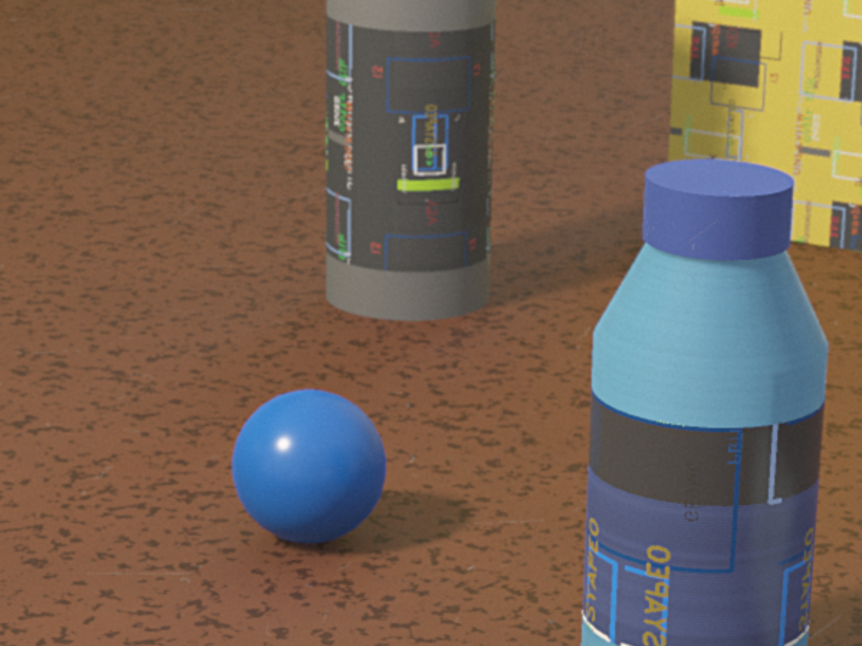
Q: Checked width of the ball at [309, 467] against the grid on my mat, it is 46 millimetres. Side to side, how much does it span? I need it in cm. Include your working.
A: Physical size ~ 4.6 cm, as given
Answer: 4.6 cm
